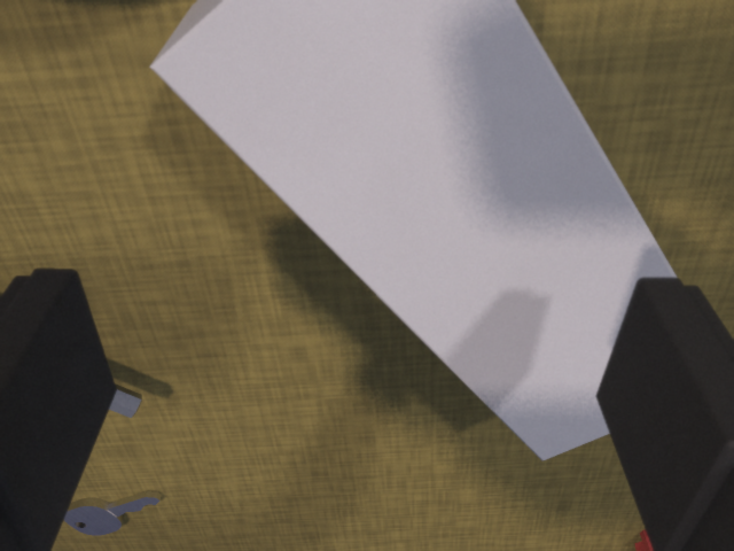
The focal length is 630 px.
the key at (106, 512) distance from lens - 0.22 m
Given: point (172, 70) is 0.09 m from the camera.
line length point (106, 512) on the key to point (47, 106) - 0.14 m
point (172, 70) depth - 0.09 m
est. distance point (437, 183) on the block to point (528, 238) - 0.02 m
